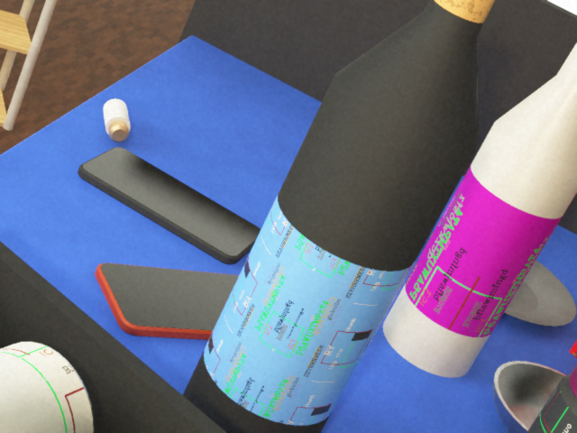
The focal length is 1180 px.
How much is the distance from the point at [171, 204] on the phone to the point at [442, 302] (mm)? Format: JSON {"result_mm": 228}
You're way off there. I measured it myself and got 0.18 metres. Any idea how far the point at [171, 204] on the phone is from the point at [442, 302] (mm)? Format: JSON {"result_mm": 180}
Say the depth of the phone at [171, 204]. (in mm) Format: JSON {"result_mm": 737}
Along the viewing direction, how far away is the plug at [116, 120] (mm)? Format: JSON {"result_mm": 788}
